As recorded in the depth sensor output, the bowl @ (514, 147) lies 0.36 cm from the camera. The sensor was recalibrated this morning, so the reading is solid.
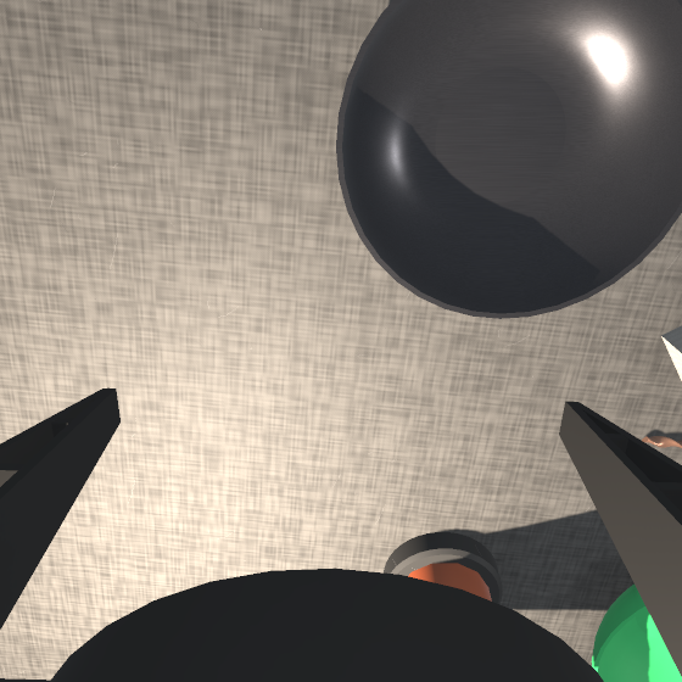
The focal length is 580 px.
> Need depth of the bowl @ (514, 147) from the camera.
Roughly 32.2 cm. The 0.36 cm figure must have the wrong number or unit.
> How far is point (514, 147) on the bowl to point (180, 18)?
approximately 19.1 cm
